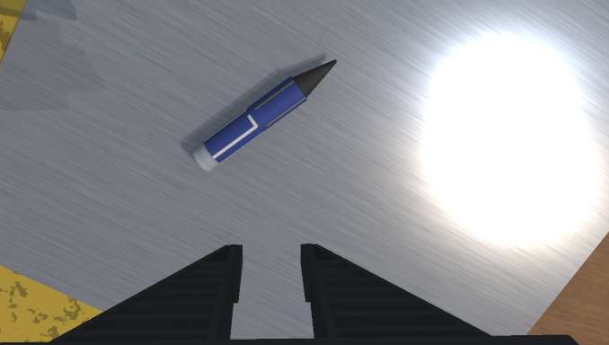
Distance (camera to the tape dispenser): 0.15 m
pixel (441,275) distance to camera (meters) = 0.351
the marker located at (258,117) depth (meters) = 0.289
